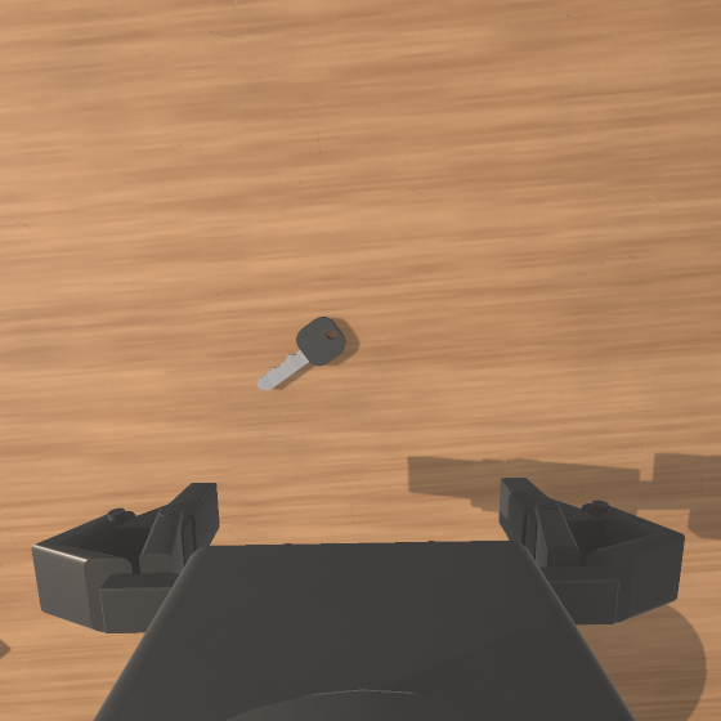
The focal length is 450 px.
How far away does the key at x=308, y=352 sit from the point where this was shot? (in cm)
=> 18.9 centimeters or so.
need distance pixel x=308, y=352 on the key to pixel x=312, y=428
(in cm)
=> The distance is about 3.5 centimeters.
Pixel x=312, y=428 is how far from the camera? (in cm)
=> It's roughly 19.9 centimeters from the lens.
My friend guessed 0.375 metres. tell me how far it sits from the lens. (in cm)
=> The depth is 19.9 centimeters.
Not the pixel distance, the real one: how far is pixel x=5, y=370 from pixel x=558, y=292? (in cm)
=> Looks like 23.7 centimeters.
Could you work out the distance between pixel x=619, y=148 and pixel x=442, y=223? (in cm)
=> My estimate is 7.4 centimeters.
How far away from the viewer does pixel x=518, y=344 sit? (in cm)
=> 19.2 centimeters from the camera.
